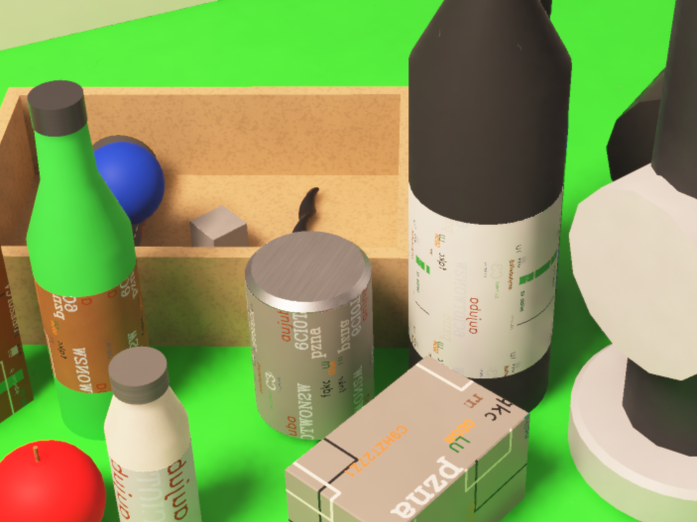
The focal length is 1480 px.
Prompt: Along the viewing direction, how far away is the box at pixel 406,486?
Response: 0.778 m.

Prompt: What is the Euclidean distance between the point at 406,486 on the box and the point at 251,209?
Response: 0.357 m.

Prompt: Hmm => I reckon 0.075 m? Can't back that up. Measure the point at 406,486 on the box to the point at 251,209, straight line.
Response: 0.357 m.

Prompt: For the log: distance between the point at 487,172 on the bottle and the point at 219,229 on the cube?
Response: 0.282 m.

